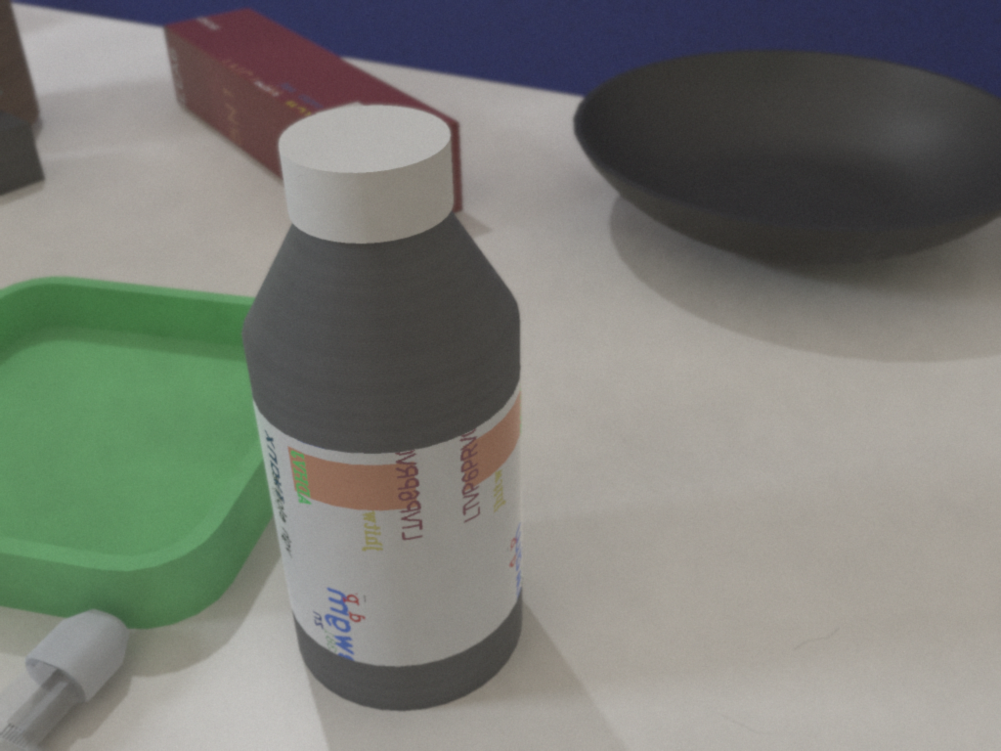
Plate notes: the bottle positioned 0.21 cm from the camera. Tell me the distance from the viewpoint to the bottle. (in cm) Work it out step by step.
0.21 cm can't be right, so I'll go by the picture.
True span ≈ 5.1 cm
Edges: (258, 430), (520, 385)
Span in the image = √((520 − 258)² + (430 − 385)²) = 266 px
Focal length ≈ 1080 px
Depth = focal length × true span ÷ span in the image = 1080 × 5.1 ÷ 266 = 20.7 cm
